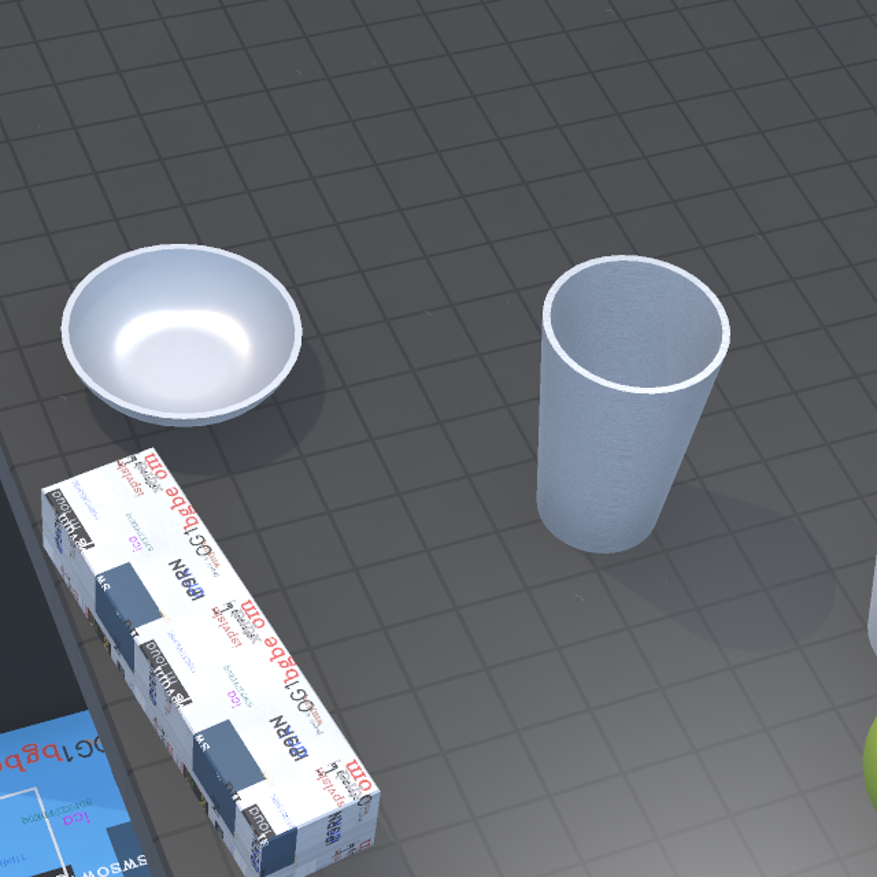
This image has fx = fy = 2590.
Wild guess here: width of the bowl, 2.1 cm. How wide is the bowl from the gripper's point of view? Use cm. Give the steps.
Distance ≈ 108.7 cm
Edges: (62, 335), (300, 335)
Apparent span = 300 - 62 = 238 px
Physical span = distance × apparent span / focal length = 108.7 × 238 / 2590 = 10.0 cm
